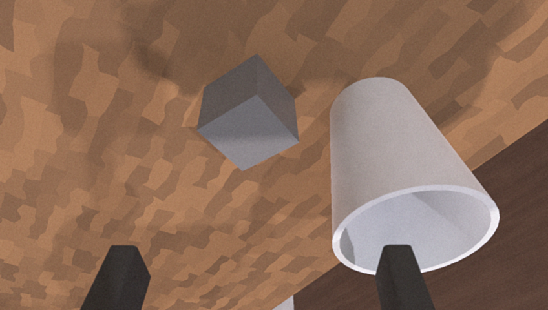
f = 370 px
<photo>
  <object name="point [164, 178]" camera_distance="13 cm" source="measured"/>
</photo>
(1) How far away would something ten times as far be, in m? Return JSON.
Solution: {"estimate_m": 1.3}
